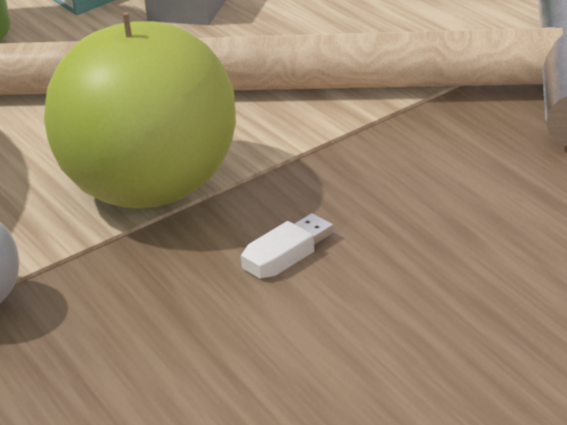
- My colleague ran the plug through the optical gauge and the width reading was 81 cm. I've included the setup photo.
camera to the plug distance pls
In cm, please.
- Approx. 58.6 cm
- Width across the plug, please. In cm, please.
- 81 cm can't be right. It looks like about 1.6 cm.
